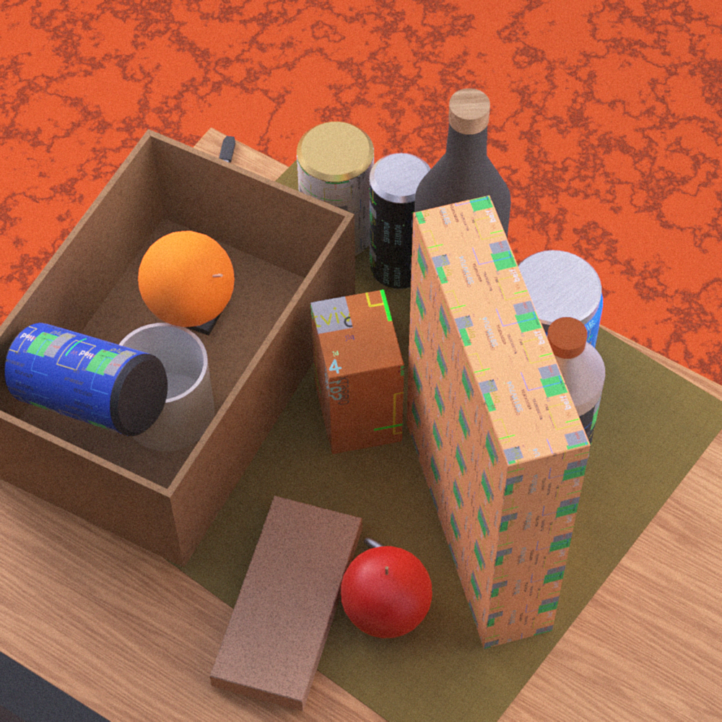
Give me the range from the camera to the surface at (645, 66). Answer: It's roughly 296.8 centimetres from the lens.
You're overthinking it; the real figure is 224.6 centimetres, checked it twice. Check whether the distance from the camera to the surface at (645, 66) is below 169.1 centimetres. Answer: no
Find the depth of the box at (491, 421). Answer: The depth is 89.8 centimetres.
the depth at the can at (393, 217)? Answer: 114.3 centimetres.
